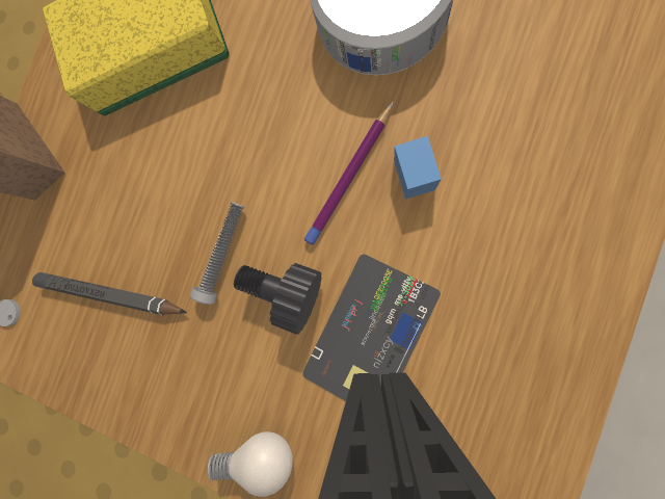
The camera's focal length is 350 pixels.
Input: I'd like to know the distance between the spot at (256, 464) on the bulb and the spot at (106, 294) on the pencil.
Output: 0.15m
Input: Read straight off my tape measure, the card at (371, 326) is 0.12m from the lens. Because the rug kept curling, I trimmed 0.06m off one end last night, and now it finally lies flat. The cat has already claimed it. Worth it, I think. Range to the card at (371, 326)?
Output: 0.12m
